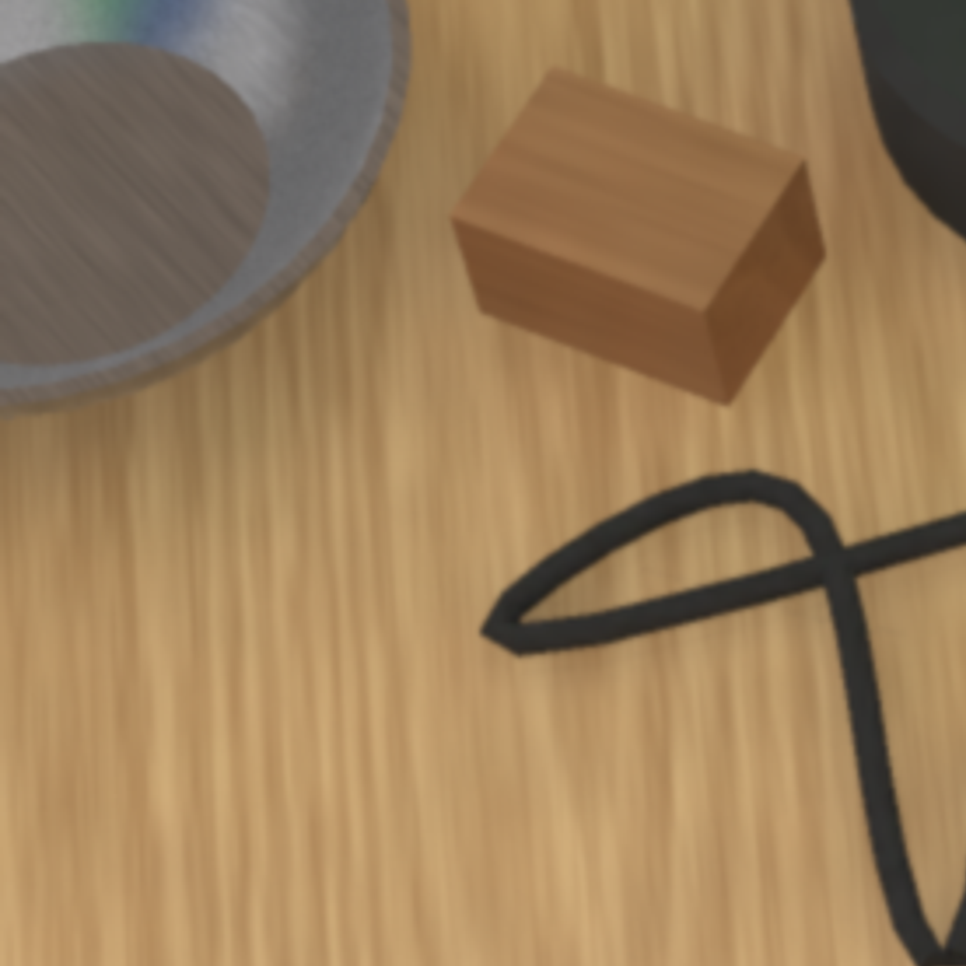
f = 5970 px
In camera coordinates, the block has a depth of 0.9 m.
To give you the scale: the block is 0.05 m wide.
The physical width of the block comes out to 0.05 m.
